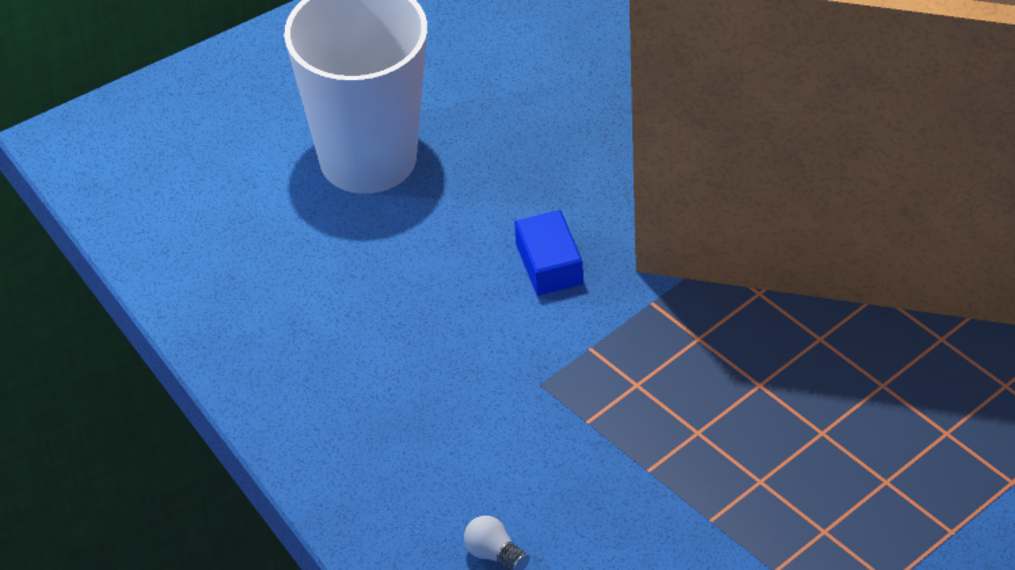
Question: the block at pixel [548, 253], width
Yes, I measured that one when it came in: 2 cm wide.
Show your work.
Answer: True size ≈ 2.0 cm (from the question)
No estimate is needed, so the answer is 2.0 cm.
